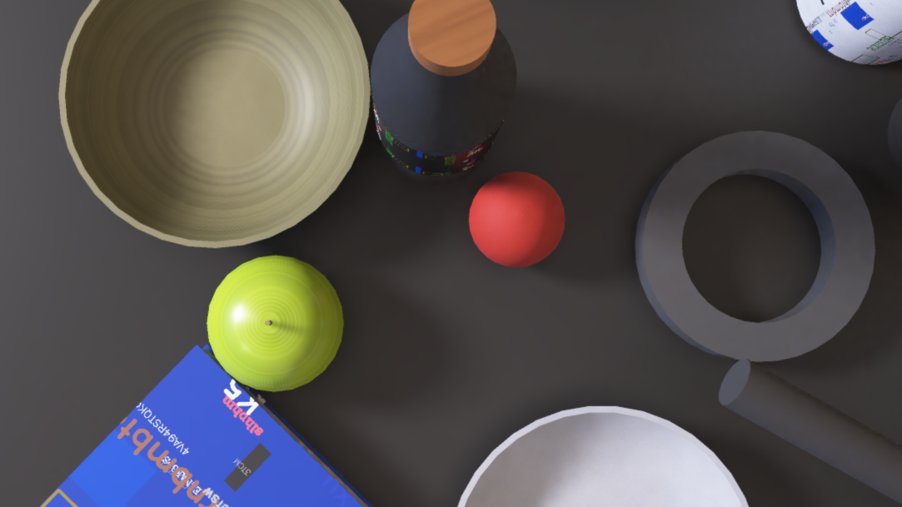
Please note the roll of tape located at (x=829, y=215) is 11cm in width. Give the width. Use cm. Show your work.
Physical size ≈ 11.0 cm (your figure)
There's nothing to calculate: the width is 11.0 cm.
